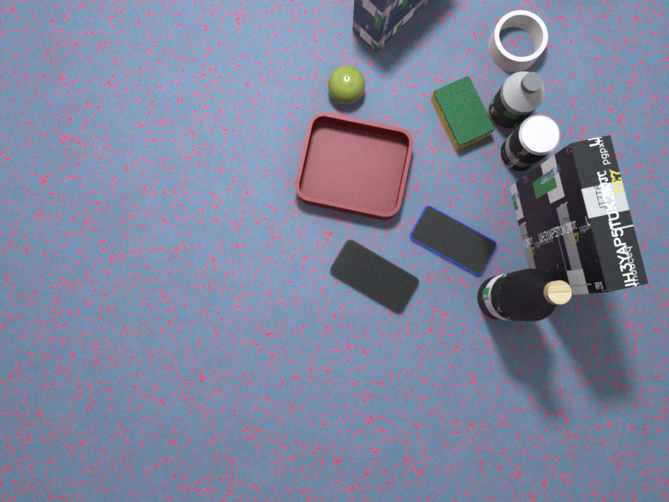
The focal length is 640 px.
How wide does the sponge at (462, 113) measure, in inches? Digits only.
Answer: 3
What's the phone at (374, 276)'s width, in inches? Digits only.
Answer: 2.7
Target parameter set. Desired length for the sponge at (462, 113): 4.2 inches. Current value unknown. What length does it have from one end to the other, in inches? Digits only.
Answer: 4.3
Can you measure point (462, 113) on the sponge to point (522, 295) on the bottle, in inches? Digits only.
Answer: 14.5
